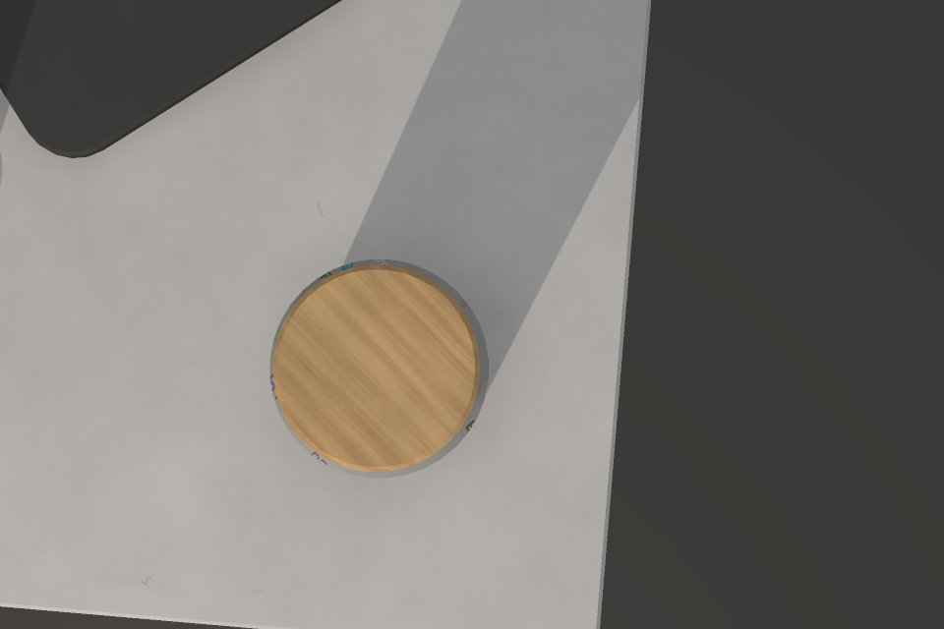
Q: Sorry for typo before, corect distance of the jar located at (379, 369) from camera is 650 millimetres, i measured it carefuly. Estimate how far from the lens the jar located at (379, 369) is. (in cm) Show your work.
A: Distance = 65.0 cm (as stated)
There's nothing to calculate: the depth is 65.0 cm.
